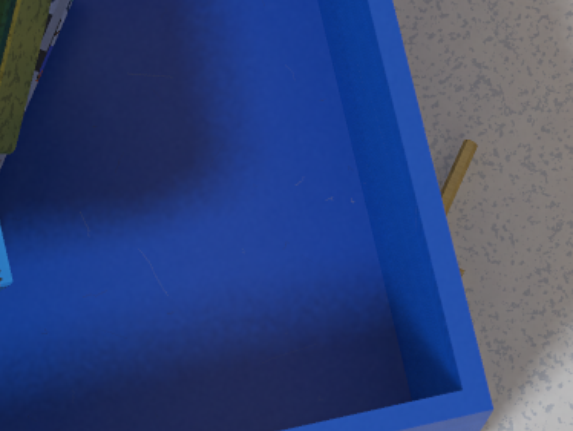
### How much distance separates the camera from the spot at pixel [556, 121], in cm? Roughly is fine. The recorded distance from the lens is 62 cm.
62 cm

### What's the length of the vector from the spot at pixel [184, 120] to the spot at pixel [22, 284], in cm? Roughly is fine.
8 cm

